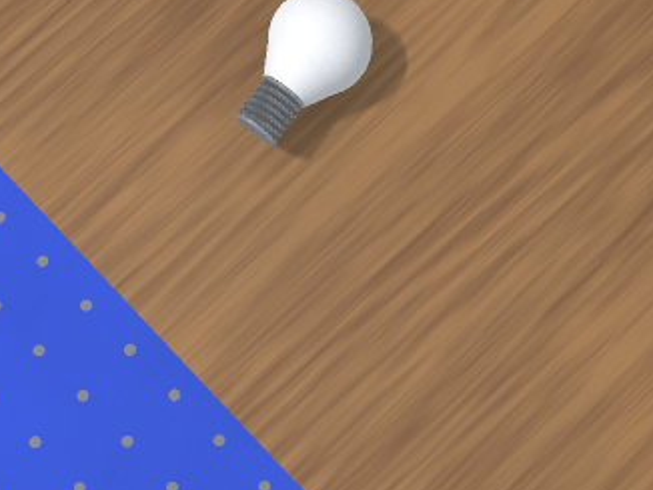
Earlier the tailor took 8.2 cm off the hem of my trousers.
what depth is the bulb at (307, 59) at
21.8 cm, roughly.
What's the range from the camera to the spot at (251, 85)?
Maybe 24.1 cm.
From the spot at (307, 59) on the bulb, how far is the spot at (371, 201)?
It comes to 3.8 cm.
